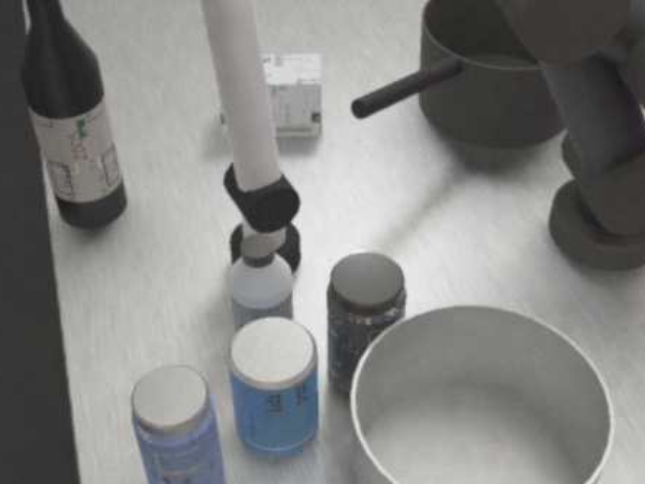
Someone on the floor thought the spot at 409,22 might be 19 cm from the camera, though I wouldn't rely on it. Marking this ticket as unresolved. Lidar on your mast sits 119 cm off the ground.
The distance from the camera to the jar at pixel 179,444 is 69 cm.
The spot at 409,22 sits 130 cm from the camera.
